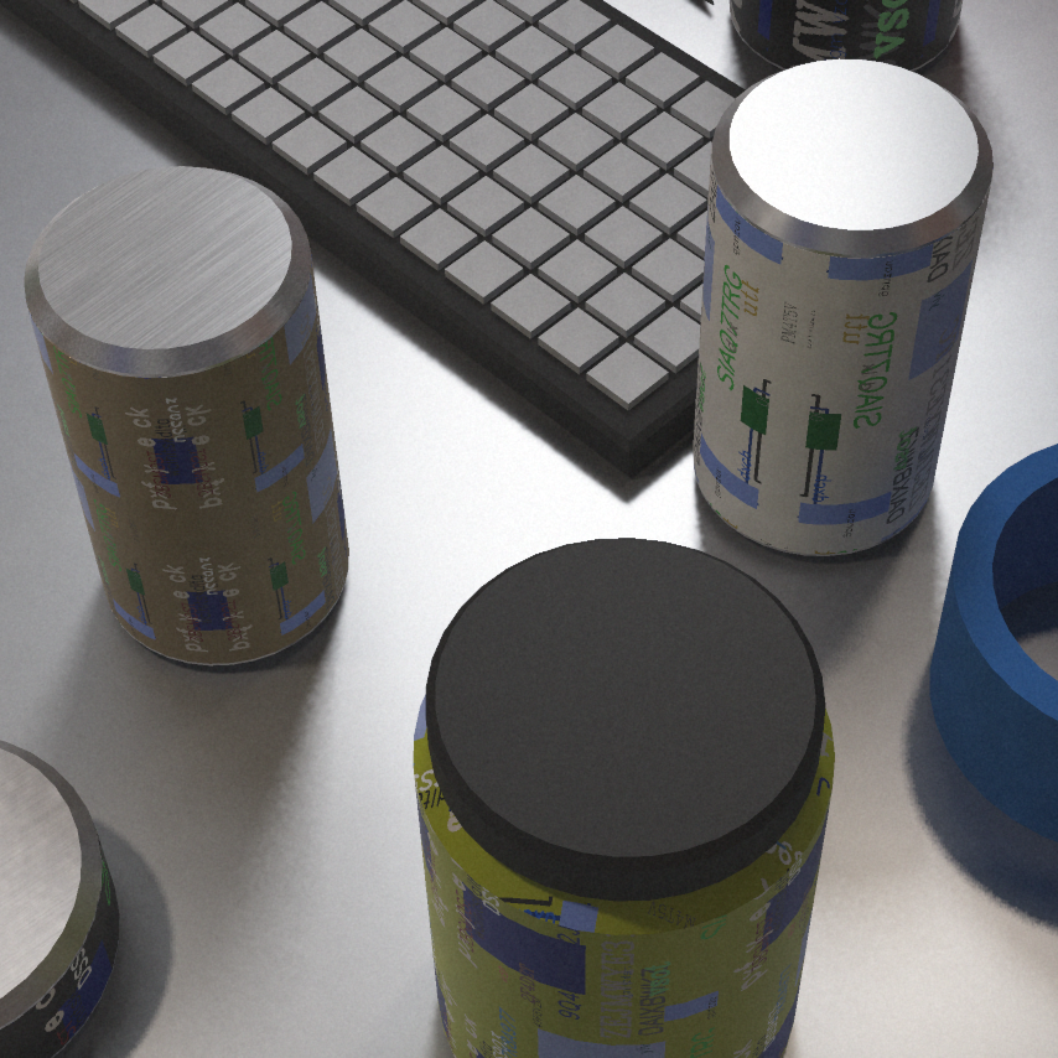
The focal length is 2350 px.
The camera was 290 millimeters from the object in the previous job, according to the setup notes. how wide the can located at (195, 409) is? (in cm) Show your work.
Depth ~ 55.9 cm
Opposite edges: (67, 450), (328, 380)
Size in the image = sqrt((328 - 67)**2 + (450 - 380)**2) = 270 px
Real size = depth * size in the image / focal length = 55.9 * 270 / 2350 = 6.4 cm
